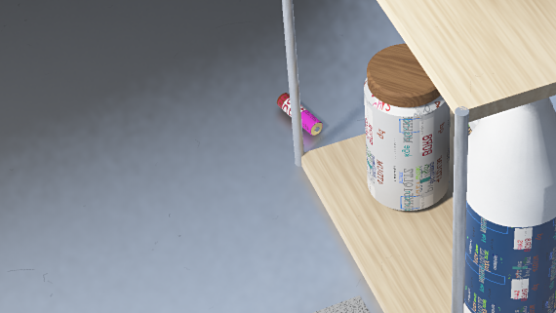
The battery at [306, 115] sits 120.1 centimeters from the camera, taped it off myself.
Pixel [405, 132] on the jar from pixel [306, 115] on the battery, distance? ~15 centimeters
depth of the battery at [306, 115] 120.1 centimeters
